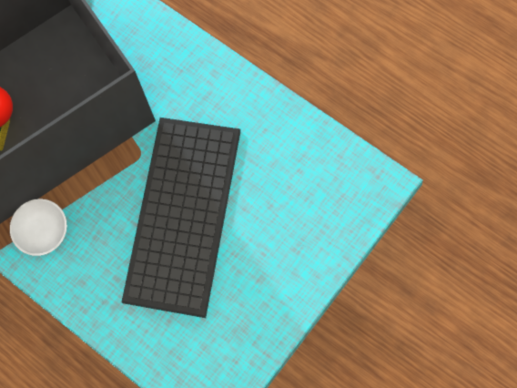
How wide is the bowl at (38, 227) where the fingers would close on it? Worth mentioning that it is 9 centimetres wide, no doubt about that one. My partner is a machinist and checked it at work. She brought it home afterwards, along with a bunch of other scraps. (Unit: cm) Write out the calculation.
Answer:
Actual size ≈ 9.0 cm (from the question)
There's nothing to calculate: the width is 9.0 cm.
